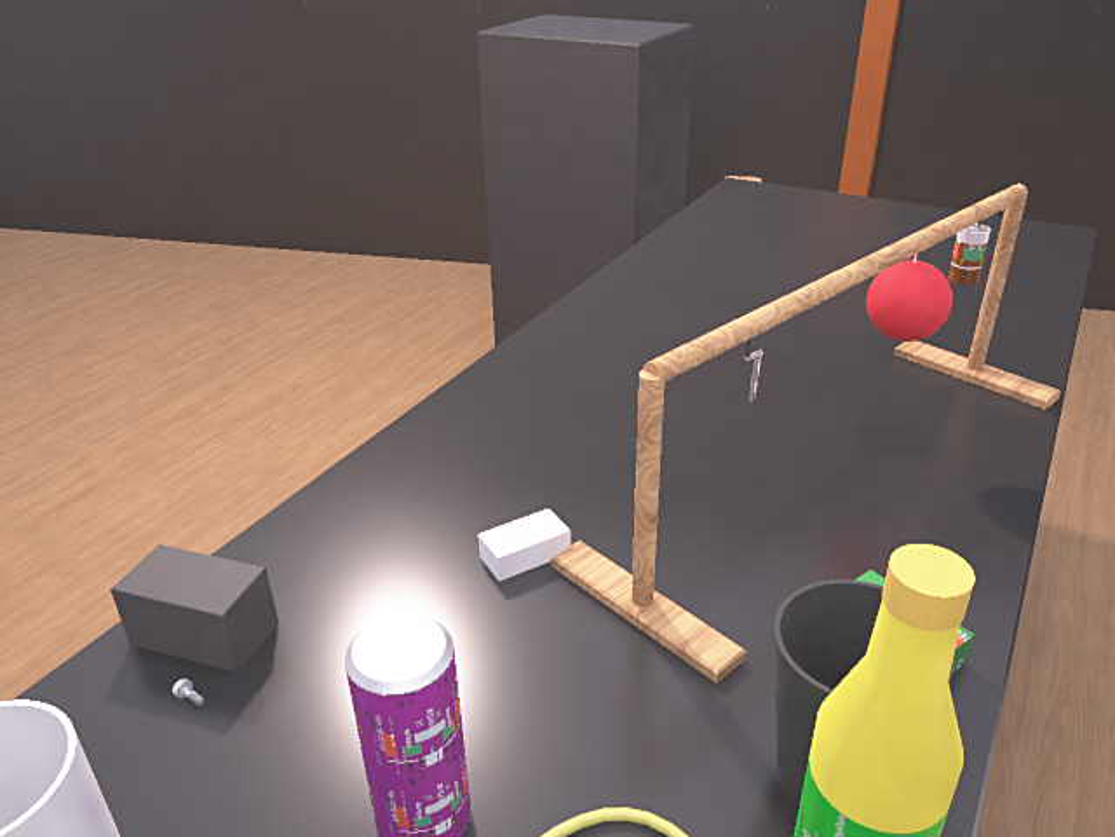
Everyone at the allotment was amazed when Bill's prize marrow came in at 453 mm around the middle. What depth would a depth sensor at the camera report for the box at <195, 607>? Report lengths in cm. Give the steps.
Real span ≈ 10.6 cm
Opposite edges: (115, 585), (274, 625)
Span in the image = √((274 - 115)² + (625 - 585)²) = 164 px
Focal length ≈ 910 px
Distance = focal length × real span / span in the image = 910 × 10.6 / 164 = 58.8 cm
